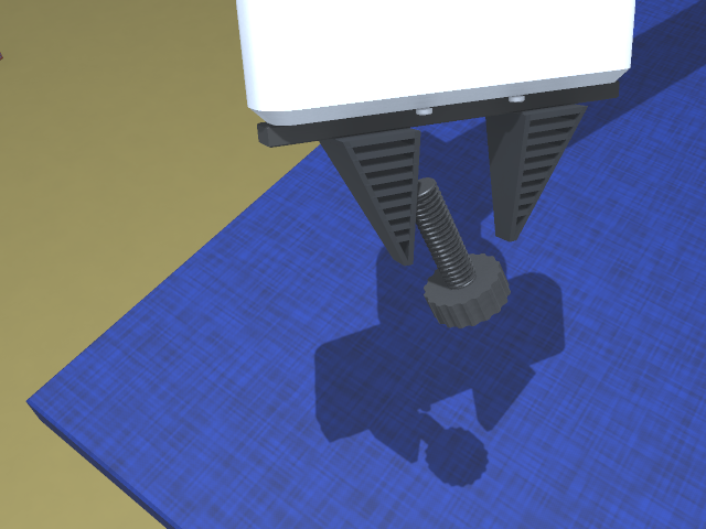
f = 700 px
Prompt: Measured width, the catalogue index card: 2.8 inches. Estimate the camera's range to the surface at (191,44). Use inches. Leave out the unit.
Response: 81.1

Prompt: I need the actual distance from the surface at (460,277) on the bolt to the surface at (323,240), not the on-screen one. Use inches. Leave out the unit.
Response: 10.6

